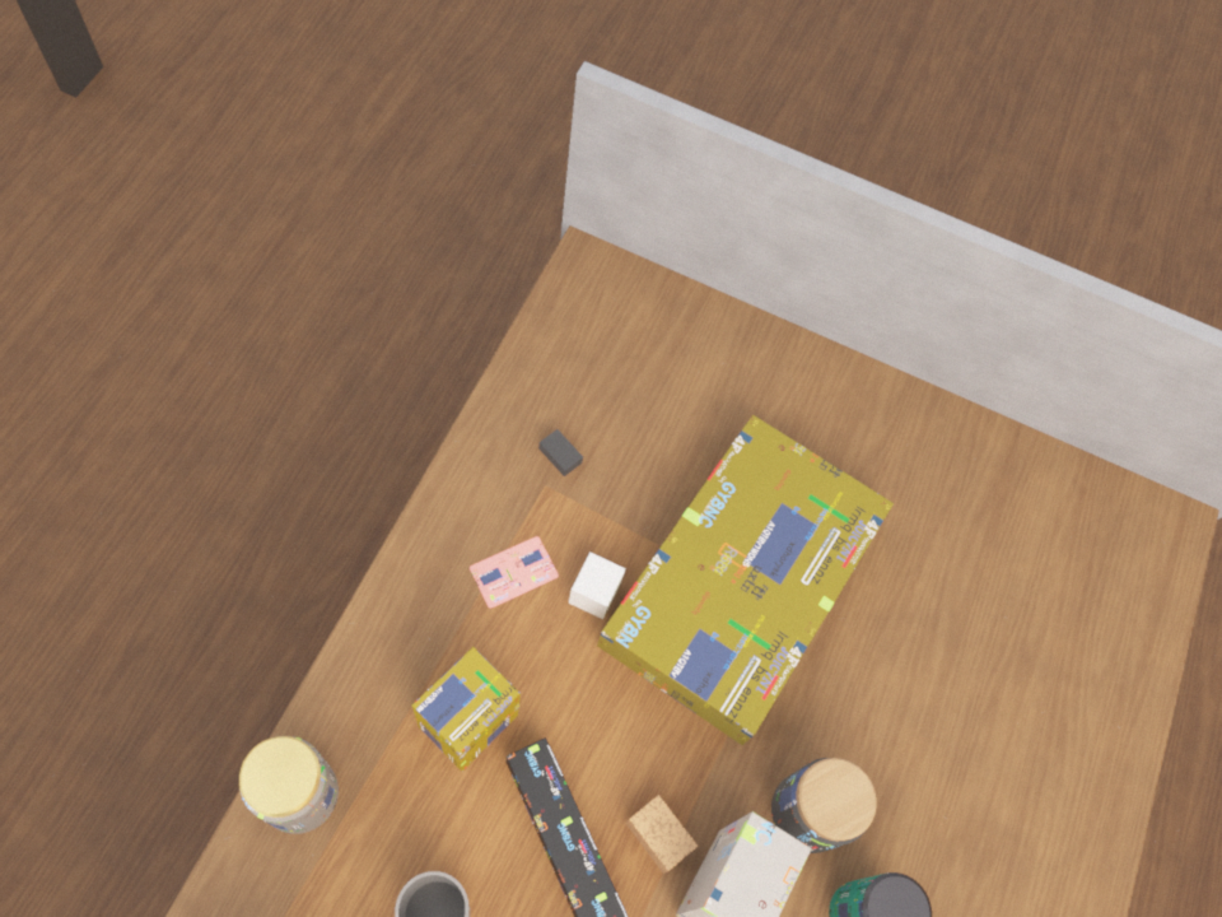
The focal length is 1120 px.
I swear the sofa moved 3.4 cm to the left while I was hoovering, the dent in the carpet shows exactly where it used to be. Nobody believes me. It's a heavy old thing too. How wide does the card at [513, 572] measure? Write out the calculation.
Depth ≈ 125.9 cm
Edge pixels: (504, 550), (524, 593)
Size in pixels = √((524 − 504)² + (593 − 550)²) = 47 px
Physical size = depth × size in pixels / focal length = 125.9 × 47 / 1120 = 5.3 cm
